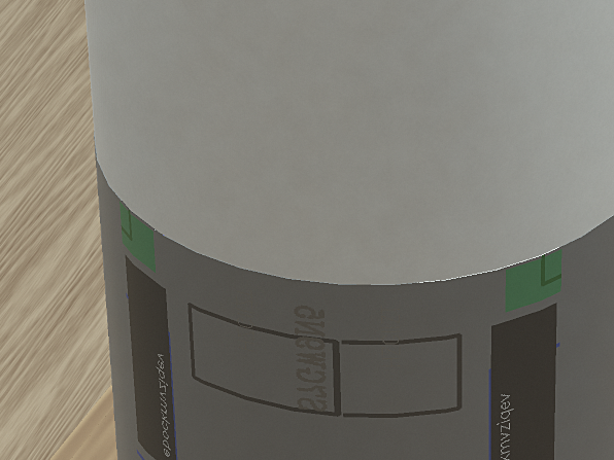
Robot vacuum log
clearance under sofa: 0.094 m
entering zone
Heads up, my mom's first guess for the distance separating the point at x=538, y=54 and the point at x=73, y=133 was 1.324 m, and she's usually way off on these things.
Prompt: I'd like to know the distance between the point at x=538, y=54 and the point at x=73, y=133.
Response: Around 1.1 m, point to point.

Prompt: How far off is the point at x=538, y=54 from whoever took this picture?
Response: The camera is 0.47 m from the point at x=538, y=54.

